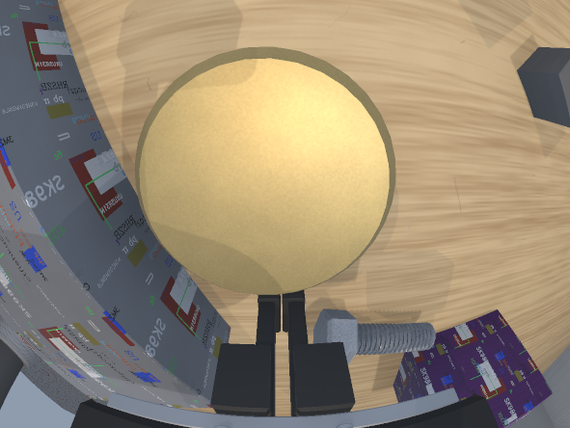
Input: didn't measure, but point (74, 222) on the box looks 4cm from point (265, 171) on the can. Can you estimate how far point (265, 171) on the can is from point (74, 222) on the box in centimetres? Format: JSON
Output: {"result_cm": 7}
